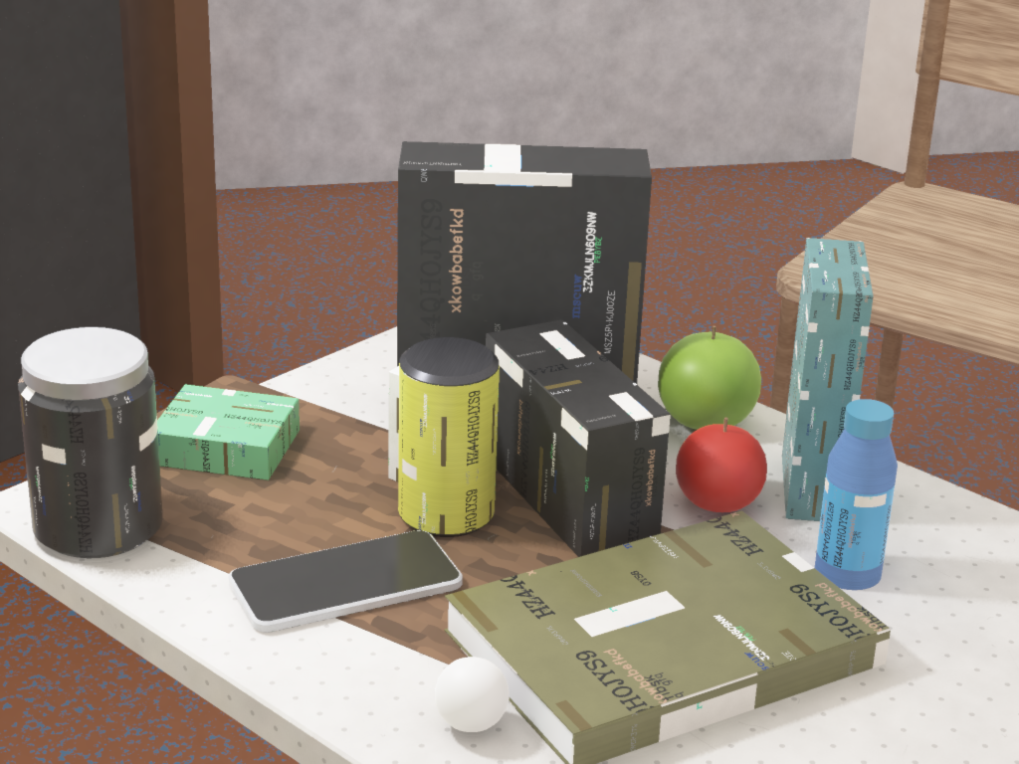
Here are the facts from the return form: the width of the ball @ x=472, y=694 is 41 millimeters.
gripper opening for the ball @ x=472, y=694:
41 millimeters
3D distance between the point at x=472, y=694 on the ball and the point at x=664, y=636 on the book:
135 millimeters
